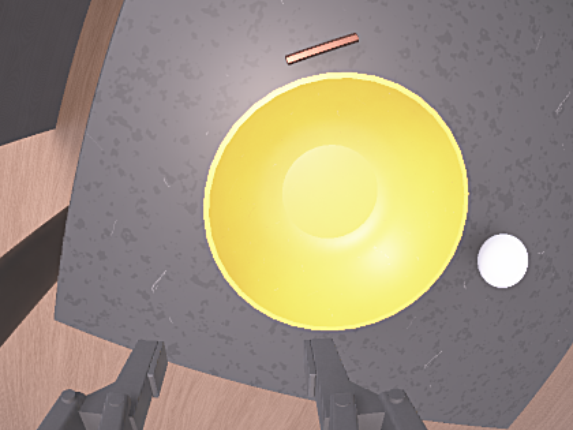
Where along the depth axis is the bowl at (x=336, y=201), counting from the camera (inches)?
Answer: I'd say 11 in.
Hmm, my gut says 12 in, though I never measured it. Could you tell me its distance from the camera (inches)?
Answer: Roughly 11 in from the viewpoint.
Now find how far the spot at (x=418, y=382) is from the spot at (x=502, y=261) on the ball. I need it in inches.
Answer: About 6 in.
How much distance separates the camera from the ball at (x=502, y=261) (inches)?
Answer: Approximately 10.5 in.
